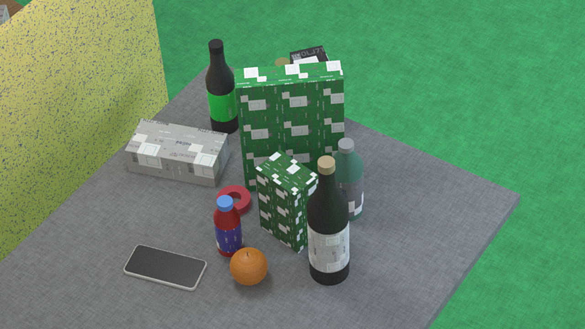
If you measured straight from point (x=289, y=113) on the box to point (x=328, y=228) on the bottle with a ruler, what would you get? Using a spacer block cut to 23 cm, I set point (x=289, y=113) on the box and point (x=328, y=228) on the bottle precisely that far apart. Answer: 23 cm.
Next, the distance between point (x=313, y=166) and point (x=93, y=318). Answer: Around 46 cm.
